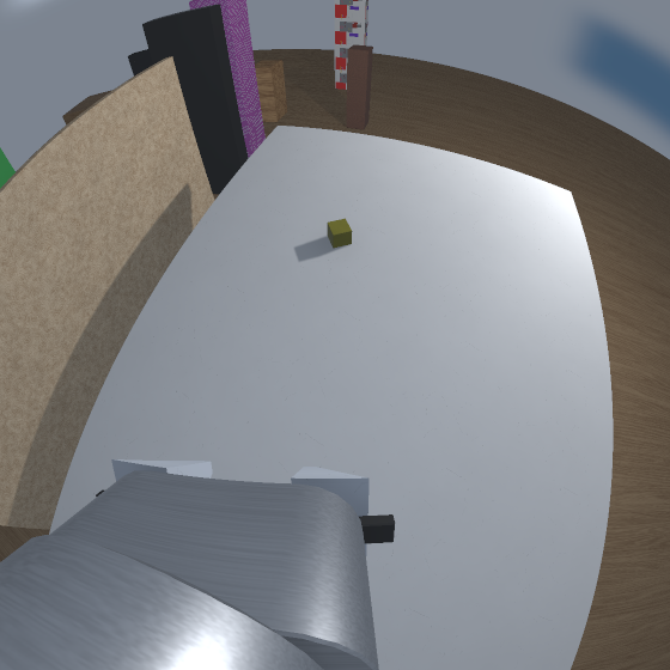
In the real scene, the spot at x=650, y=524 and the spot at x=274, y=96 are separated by 3.501 m, point to point.
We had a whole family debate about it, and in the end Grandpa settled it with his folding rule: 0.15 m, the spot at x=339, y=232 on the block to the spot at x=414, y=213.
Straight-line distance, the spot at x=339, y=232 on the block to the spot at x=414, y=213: 0.15 m.
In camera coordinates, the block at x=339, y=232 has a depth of 0.46 m.
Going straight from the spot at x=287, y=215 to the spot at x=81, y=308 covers 0.476 m.
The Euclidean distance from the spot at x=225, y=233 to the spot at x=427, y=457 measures 0.433 m.
